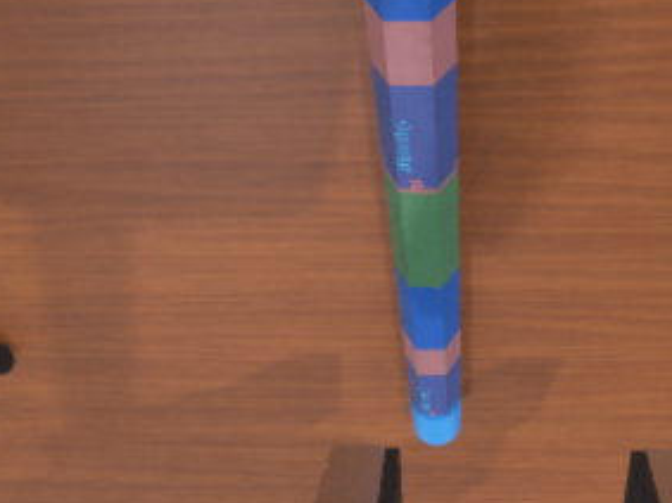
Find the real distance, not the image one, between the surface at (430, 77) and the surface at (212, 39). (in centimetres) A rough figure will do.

approx 3 cm

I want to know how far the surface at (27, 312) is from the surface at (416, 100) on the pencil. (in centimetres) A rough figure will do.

It comes to 10 cm.

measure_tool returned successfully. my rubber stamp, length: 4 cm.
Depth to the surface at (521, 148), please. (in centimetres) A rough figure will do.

Maybe 11 cm.

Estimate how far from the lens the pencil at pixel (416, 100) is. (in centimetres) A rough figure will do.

Maybe 9 cm.

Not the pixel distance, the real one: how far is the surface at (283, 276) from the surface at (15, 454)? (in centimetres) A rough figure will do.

~12 cm

